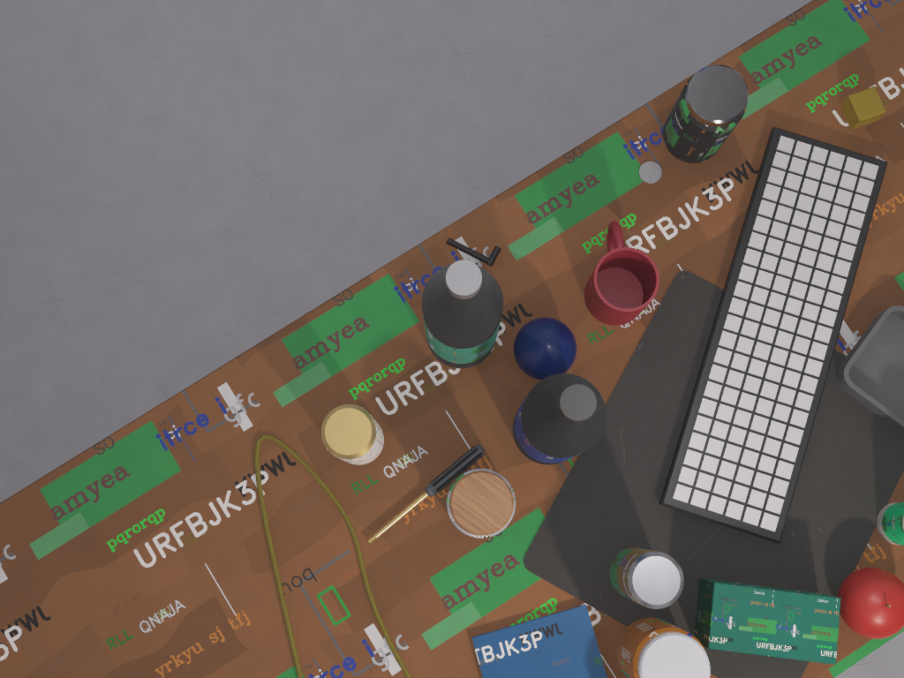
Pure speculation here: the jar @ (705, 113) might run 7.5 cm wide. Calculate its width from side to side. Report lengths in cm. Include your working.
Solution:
Distance from the camera ≈ 116.9 cm
Endpoints: (678, 97), (732, 130)
Size in pixels = √((732 − 678)² + (130 − 97)²) = 63 px
Focal length ≈ 1150 px
Physical size = distance from the camera × size in pixels / focal length = 116.9 × 63 / 1150 = 6.4 cm
